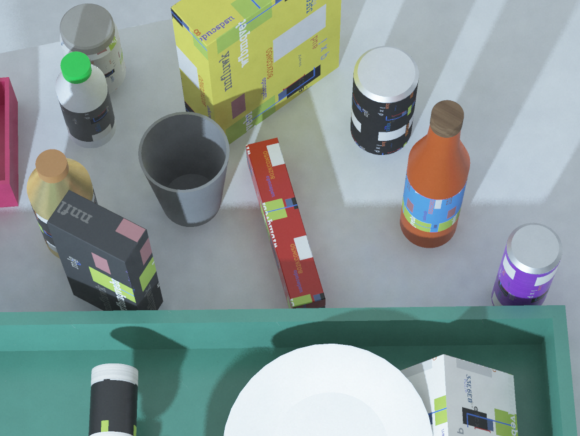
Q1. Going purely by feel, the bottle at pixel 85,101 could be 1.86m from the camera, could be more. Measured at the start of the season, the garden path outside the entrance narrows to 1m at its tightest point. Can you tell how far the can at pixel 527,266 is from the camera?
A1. The camera is 1.39m from the can at pixel 527,266.

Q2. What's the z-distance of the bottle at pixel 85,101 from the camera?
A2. Approximately 1.52m.

